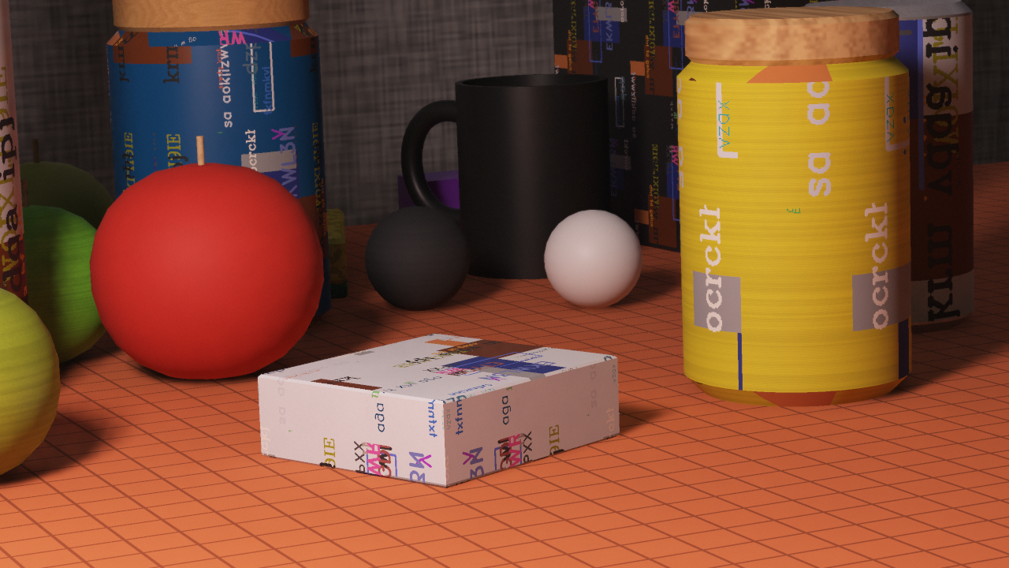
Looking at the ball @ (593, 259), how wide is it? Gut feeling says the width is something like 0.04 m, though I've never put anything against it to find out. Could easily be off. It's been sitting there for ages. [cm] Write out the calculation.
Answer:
Depth ≈ 100.9 cm
Edge pixels: (545, 259), (642, 259)
Size in pixels = 642 - 545 = 97 px
Focal length ≈ 2520 px
Physical size = depth × size in pixels / focal length = 100.9 × 97 / 2520 = 3.9 cm
